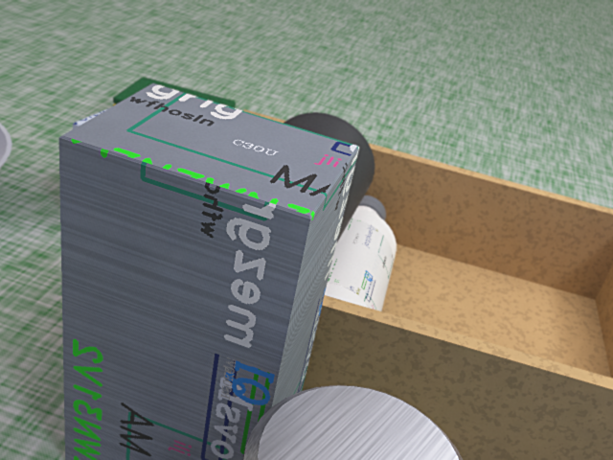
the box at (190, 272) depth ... 247 mm.
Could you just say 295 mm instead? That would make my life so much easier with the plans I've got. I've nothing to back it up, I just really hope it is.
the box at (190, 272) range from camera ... 247 mm.
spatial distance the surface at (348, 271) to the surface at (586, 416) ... 144 mm.
